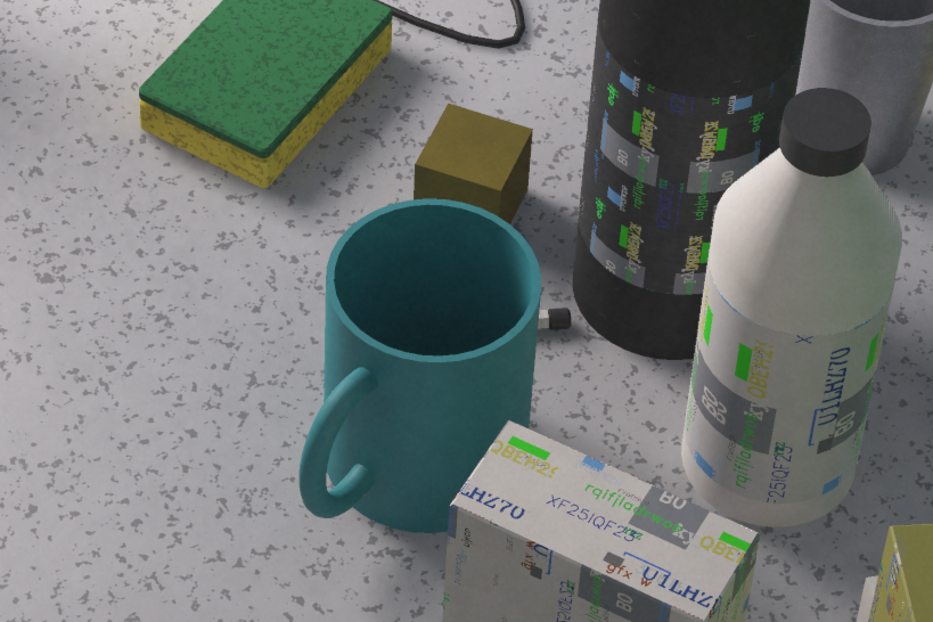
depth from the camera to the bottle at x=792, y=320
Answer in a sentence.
The distance from the camera to the bottle at x=792, y=320 is 1195 millimeters.
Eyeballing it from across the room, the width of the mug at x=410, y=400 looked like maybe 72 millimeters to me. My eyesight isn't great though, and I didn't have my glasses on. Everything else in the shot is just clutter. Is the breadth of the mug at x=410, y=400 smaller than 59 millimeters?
no
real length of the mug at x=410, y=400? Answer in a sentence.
The true length of the mug at x=410, y=400, not its pixel size, is 127 millimeters.
